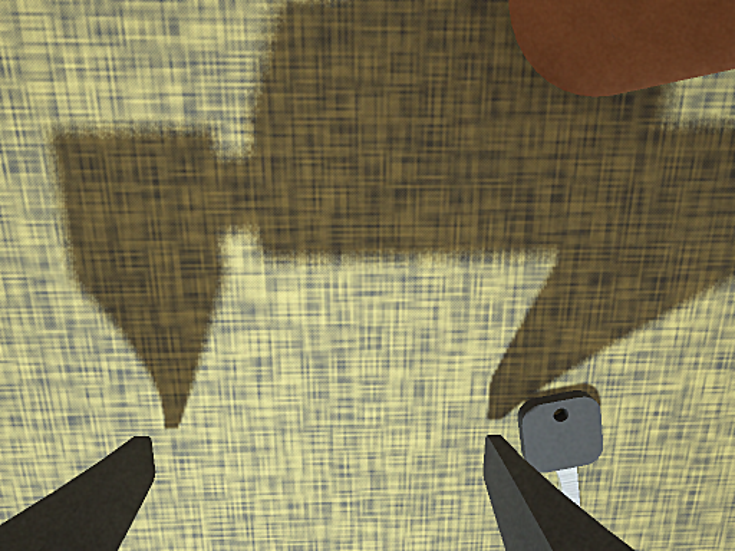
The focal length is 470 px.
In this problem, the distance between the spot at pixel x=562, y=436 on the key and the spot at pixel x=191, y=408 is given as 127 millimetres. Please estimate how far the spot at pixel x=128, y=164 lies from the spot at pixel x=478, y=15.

109 millimetres

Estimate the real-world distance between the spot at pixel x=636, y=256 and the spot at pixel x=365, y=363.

It comes to 95 millimetres.

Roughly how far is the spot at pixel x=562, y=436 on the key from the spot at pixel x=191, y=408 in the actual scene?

That's given as 127 millimetres.

